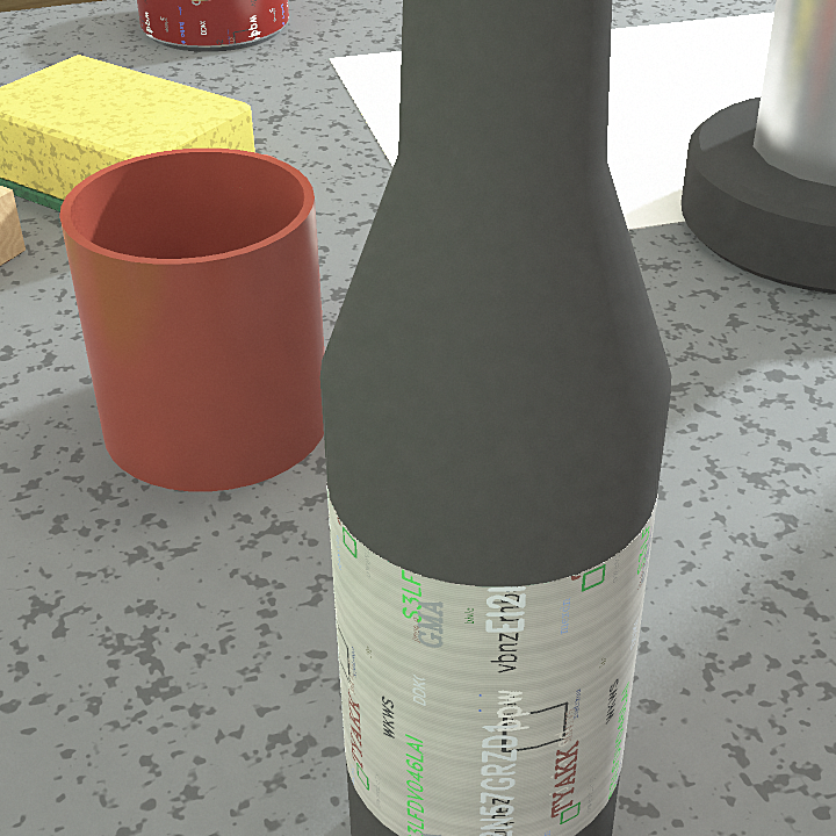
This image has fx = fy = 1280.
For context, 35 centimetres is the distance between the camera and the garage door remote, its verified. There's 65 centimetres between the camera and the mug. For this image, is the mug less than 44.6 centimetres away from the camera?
no
